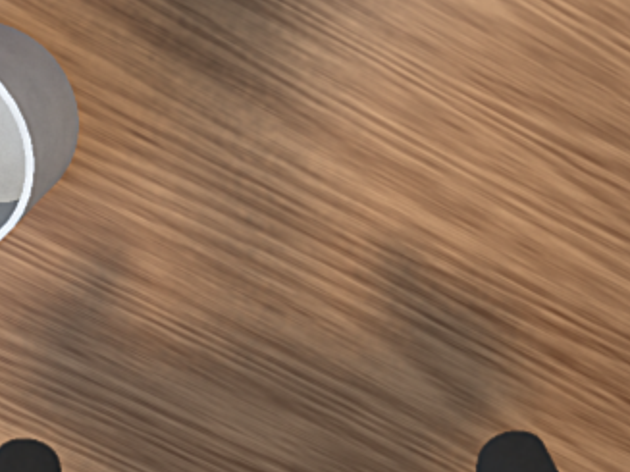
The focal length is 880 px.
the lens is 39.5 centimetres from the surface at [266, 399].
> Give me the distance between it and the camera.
39.5 centimetres
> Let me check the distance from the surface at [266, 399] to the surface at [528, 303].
12 centimetres
